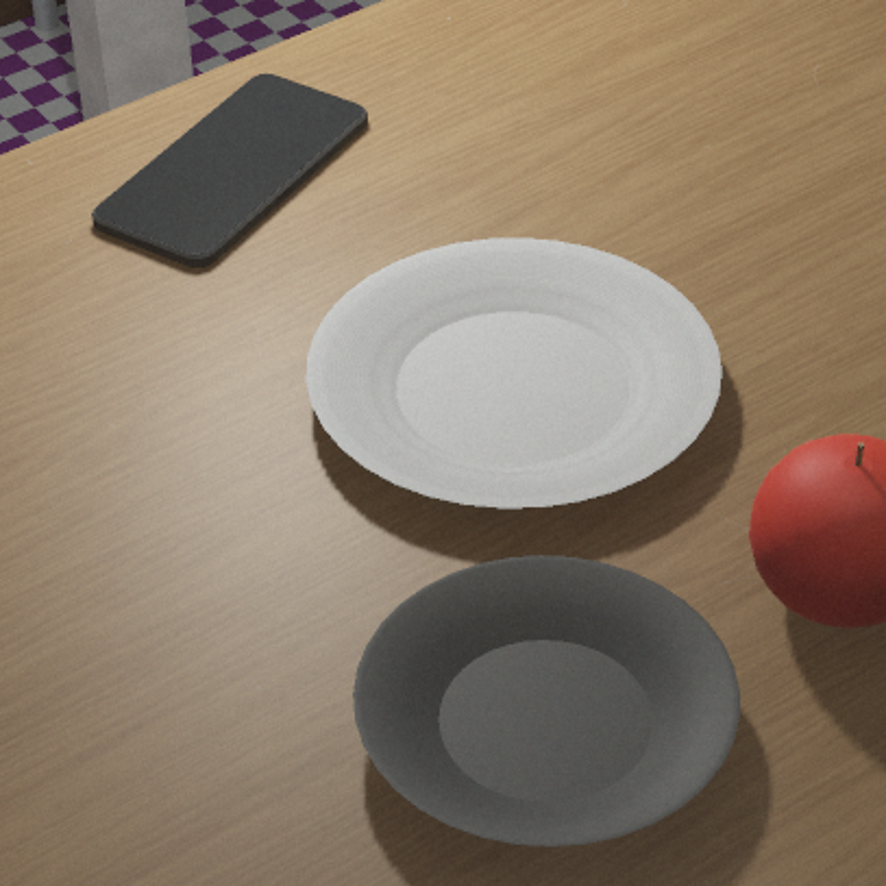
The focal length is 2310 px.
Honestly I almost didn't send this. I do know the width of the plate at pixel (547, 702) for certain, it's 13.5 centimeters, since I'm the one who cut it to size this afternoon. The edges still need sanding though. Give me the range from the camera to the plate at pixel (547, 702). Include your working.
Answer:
Actual size = 13.5 cm, as given
Edges: (353, 700), (739, 700)
Size in the image = 739 - 353 = 386 px
Distance = focal length * actual size / size in the image = 2310 * 13.5 / 386 = 80.8 cm
